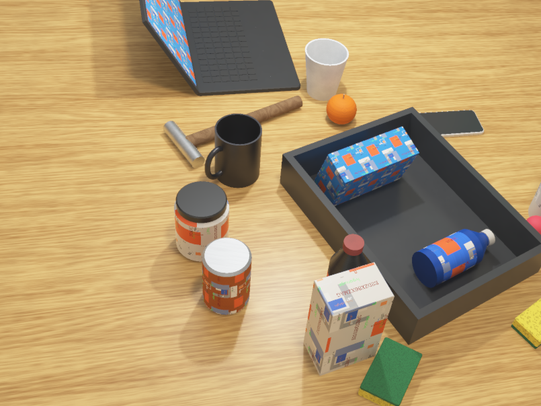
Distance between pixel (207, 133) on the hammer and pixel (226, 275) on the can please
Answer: about 402 millimeters
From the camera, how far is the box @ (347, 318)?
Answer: about 997 millimeters
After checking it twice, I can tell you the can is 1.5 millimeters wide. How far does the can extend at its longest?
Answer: about 124 millimeters
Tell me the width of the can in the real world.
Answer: Roughly 70 millimeters. The 1.5 millimeters figure must have the wrong number or unit.
